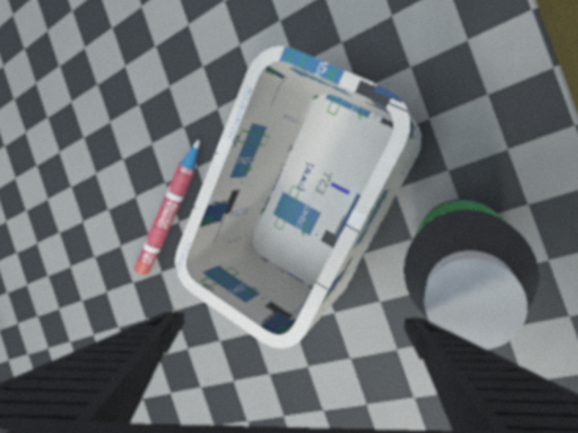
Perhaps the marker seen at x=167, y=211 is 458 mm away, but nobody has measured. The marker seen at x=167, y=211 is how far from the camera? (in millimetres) The camera is 316 millimetres from the marker seen at x=167, y=211.
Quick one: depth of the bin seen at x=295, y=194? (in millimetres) About 282 millimetres.
